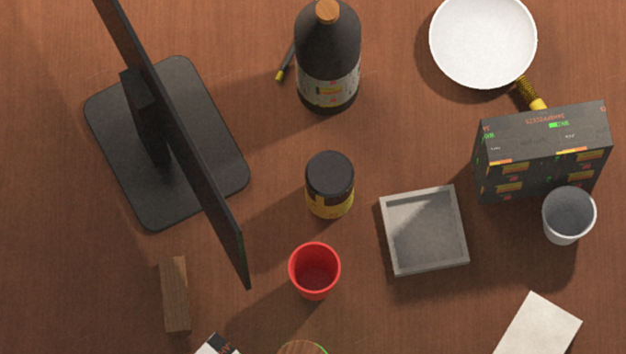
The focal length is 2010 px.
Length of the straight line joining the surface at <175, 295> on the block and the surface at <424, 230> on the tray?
35 centimetres
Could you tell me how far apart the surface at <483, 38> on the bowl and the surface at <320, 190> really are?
36 centimetres
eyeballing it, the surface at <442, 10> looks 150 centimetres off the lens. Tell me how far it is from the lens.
282 centimetres
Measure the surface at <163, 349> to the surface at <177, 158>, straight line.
26 centimetres
